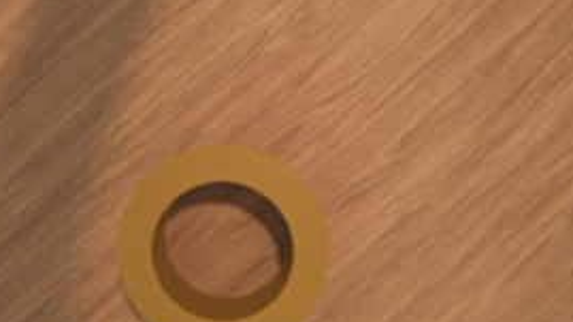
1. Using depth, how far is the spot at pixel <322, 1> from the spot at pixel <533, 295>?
23.7 cm
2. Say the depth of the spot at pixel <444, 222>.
35.7 cm
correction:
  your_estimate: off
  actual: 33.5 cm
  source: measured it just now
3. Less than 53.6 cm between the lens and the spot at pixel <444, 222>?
yep
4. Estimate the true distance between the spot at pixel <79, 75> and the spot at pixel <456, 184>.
22.9 cm
